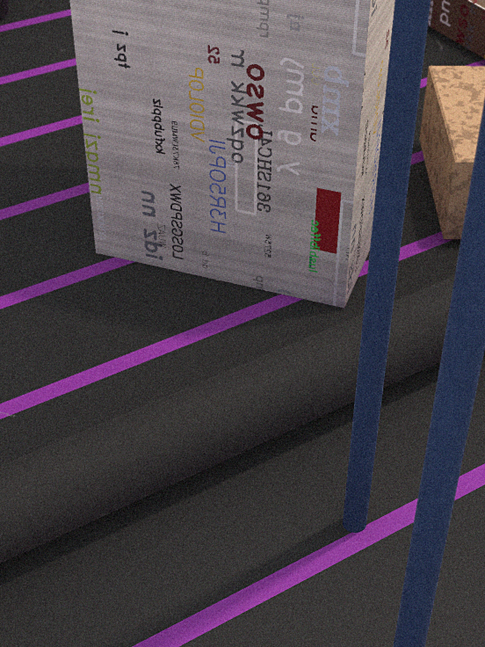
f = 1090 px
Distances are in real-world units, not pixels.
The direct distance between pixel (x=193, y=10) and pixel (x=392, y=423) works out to 143 millimeters.
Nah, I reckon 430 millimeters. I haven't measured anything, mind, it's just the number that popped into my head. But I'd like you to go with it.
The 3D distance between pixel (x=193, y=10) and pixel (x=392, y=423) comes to 143 millimeters.
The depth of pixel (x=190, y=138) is 368 millimeters.
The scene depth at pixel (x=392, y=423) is 348 millimeters.
